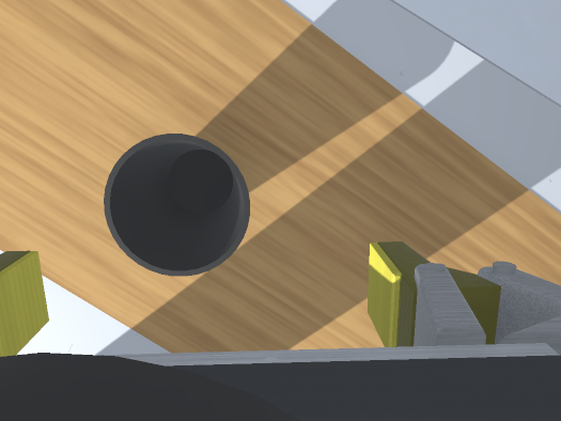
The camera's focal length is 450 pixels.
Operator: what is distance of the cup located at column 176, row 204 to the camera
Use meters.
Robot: 0.308 meters.
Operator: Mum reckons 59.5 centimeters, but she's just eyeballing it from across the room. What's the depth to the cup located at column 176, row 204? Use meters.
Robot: 0.308 meters.
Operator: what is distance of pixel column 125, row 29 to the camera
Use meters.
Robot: 0.291 meters.
